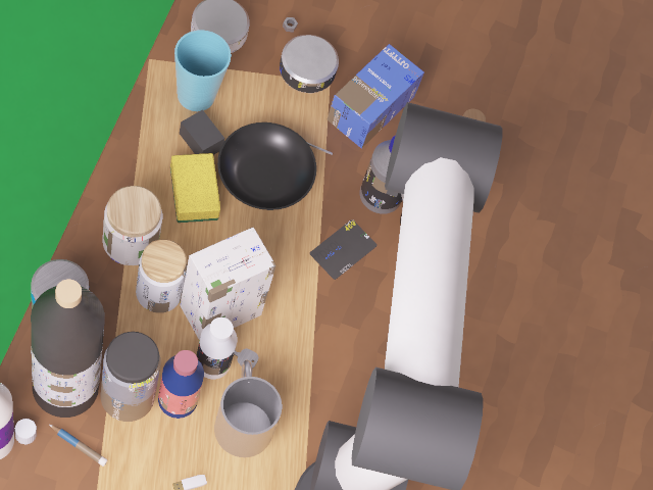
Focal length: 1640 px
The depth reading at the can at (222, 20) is 2.4 m.
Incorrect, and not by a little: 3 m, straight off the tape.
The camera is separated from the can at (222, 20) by 3 m.
